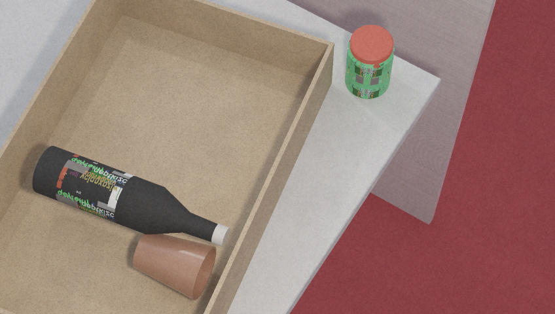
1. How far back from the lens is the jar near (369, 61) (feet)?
5.4 ft
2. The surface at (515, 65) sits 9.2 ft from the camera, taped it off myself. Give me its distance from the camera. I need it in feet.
9.2 ft
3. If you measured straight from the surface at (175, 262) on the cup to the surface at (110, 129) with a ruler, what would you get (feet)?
1 ft
